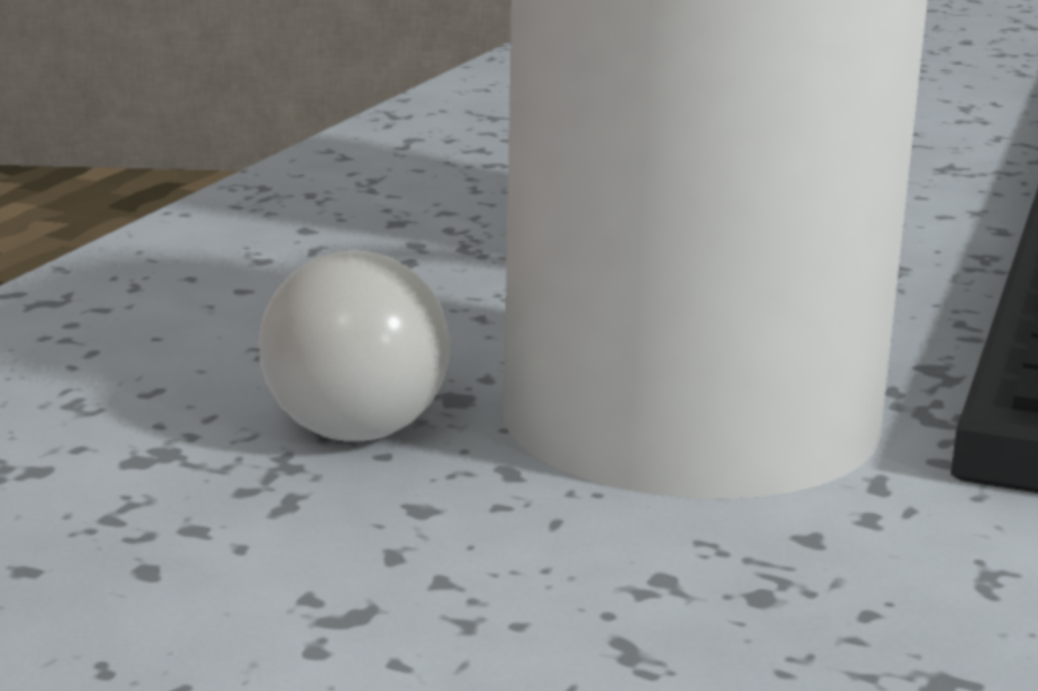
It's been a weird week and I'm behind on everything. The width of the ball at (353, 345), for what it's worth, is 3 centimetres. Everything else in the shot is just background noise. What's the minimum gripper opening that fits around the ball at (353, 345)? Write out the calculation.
Physical size = 3.0 cm (given)
There's nothing to calculate: the width is 3.0 cm.
